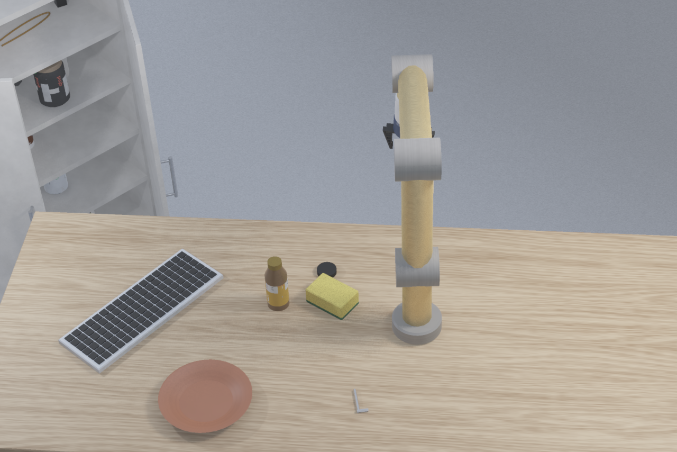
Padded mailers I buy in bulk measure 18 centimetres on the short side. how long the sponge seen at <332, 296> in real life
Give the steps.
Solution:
Depth ≈ 289.2 cm
Edge pixels: (310, 284), (354, 307)
Apparent size = √((354 - 310)² + (307 - 284)²) = 50 px
Focal length ≈ 1360 px
Real size = depth · apparent size / focal length = 289.2 · 50 / 1360 = 10.6 cm
